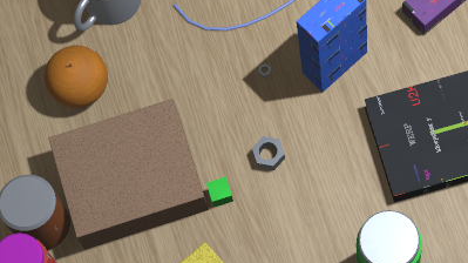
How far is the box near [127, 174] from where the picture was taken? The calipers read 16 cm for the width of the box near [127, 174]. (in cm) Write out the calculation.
Real size = 16.0 cm (your figure)
Edges: (65, 194), (190, 154)
Size in pixels = √((190 - 65)² + (194 - 154)²) = 131 px
Focal length ≈ 1580 px
Distance = focal length · real size / size in pixels = 1580 · 16.0 / 131 = 193.0 cm
